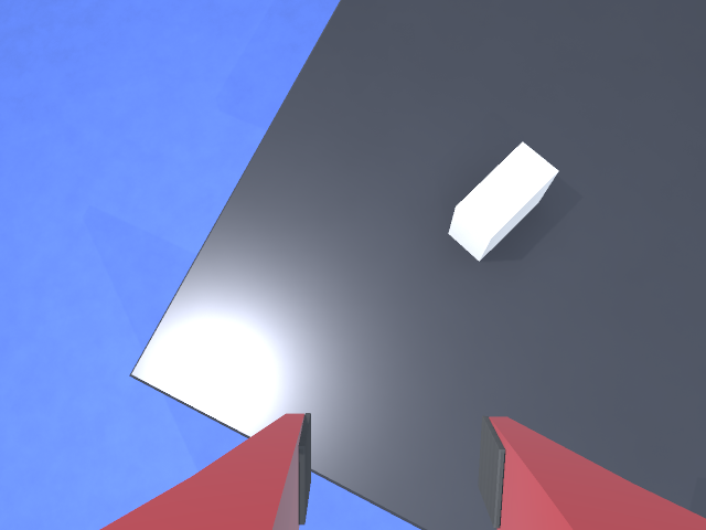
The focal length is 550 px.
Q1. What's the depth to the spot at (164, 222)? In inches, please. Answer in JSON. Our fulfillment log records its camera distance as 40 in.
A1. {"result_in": 40}

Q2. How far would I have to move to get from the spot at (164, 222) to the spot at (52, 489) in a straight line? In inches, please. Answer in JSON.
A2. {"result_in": 18.9}

